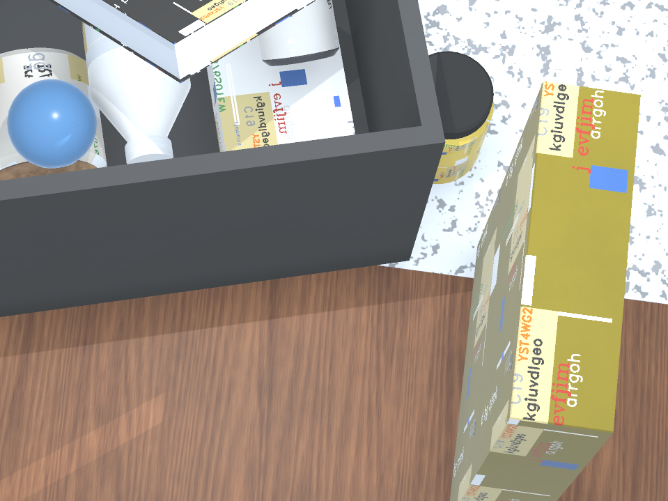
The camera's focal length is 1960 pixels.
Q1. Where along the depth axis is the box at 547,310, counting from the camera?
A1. 105.4 cm

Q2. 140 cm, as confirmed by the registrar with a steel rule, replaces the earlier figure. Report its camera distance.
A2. 140 cm

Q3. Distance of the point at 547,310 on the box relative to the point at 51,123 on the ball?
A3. 47.1 cm

